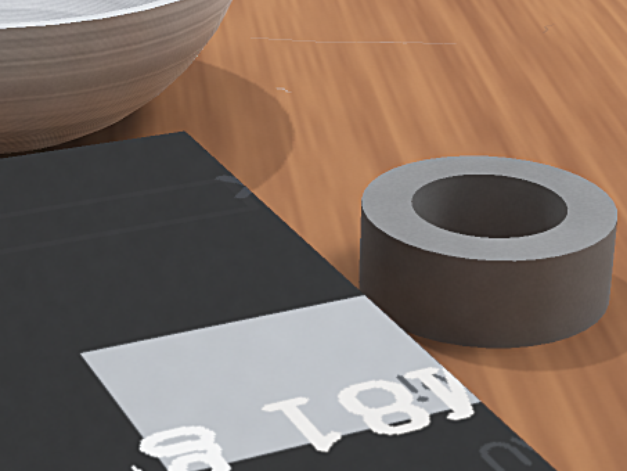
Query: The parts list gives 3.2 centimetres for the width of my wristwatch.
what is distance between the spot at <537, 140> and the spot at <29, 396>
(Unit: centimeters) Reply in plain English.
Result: A straight line from the spot at <537, 140> to the spot at <29, 396> would be 21.3 centimetres long.
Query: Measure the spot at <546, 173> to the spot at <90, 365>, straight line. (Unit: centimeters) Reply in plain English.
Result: The straight-line distance between the spot at <546, 173> and the spot at <90, 365> is 13.8 centimetres.
